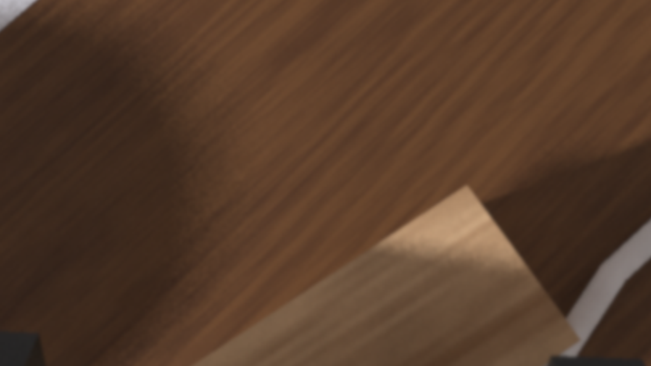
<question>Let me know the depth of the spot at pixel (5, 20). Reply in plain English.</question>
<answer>The distance between the lens and the spot at pixel (5, 20) is 0.175 m.</answer>
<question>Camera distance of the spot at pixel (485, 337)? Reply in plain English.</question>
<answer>The spot at pixel (485, 337) sits 0.125 m from the camera.</answer>
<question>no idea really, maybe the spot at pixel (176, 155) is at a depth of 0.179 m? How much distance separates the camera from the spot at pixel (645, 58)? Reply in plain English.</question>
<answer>The distance from the camera to the spot at pixel (645, 58) is 0.167 m.</answer>
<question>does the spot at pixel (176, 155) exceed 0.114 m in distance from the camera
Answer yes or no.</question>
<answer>yes</answer>
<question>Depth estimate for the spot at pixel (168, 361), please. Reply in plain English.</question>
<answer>The depth of the spot at pixel (168, 361) is 0.155 m.</answer>
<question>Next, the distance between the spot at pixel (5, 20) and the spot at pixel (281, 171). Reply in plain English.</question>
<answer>Measured point to point, the spot at pixel (5, 20) and the spot at pixel (281, 171) are 0.077 m apart.</answer>
